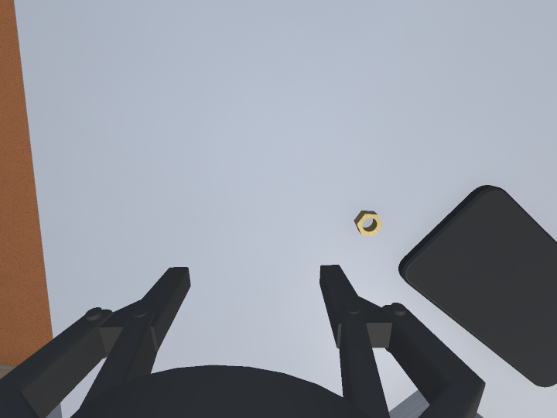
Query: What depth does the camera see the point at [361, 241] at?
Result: 163 mm
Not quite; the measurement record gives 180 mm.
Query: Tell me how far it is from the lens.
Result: 180 mm
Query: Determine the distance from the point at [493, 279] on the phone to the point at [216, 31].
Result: 231 mm
